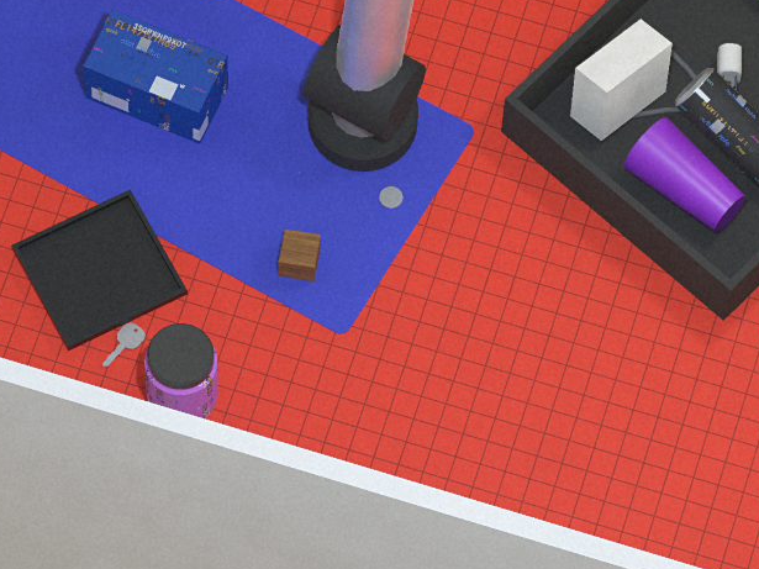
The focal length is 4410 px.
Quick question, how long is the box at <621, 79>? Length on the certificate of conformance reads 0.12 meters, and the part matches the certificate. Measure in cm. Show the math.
Real span = 12.0 cm (your figure)
So the length is 12.0 cm.
